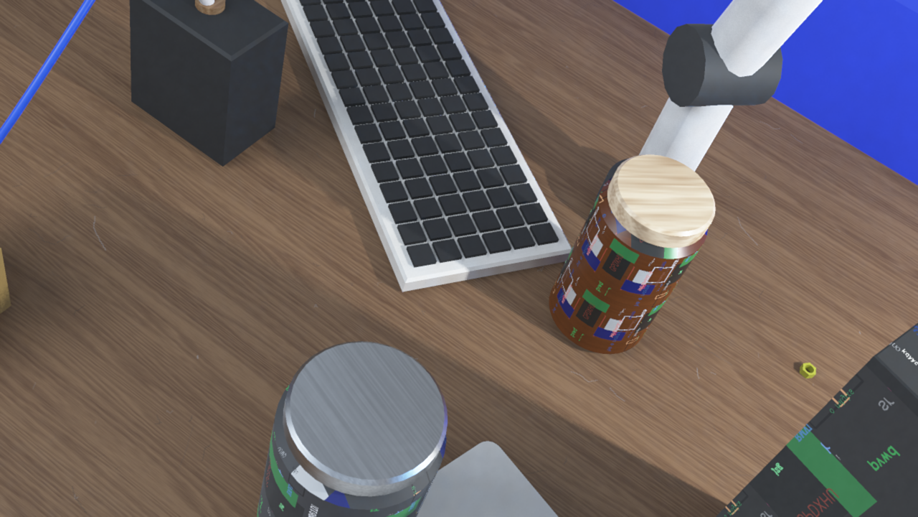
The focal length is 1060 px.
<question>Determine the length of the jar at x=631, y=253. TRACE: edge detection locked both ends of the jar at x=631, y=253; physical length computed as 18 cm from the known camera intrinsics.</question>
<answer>18 cm</answer>
